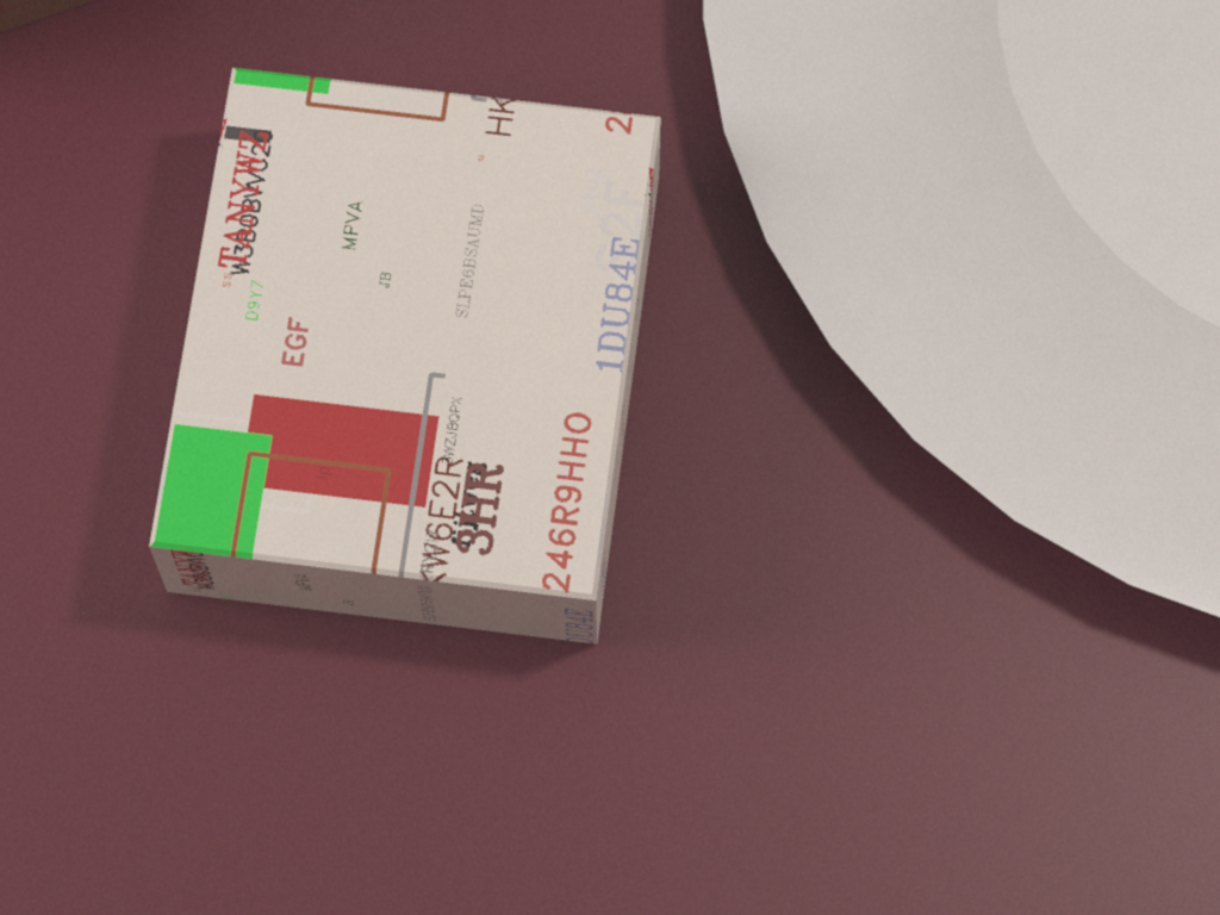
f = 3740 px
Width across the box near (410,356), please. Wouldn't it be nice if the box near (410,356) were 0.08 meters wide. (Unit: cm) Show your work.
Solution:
Distance ≈ 64.0 cm
Opposite edges: (188, 324), (631, 383)
Size in pixels = sqrt((631 - 188)^2 + (383 - 324)^2) = 447 px
Physical size = distance * size in pixels / focal length = 64.0 * 447 / 3740 = 7.6 cm
